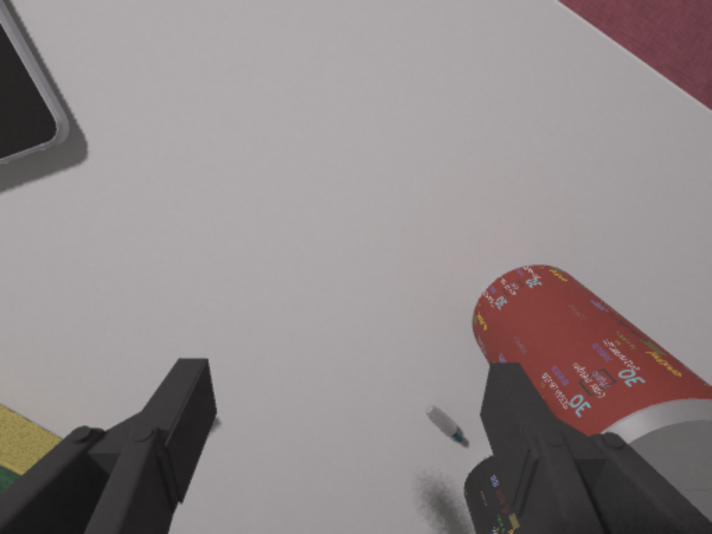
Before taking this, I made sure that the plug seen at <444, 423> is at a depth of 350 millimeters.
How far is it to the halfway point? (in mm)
175

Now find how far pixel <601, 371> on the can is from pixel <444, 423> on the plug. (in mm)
177

